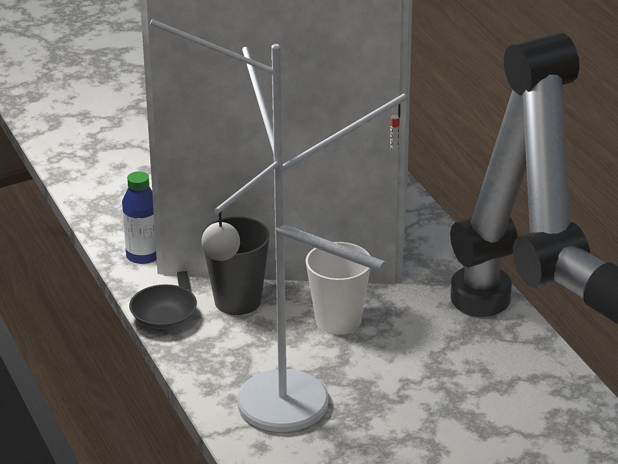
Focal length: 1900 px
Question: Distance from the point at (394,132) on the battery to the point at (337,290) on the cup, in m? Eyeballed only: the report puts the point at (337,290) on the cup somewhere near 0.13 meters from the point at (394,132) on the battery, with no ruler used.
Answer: approx. 0.28 meters

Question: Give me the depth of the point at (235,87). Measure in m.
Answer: approx. 2.48 meters

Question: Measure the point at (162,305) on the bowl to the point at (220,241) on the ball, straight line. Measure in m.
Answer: approx. 0.53 meters

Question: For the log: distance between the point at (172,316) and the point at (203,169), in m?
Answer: approx. 0.2 meters

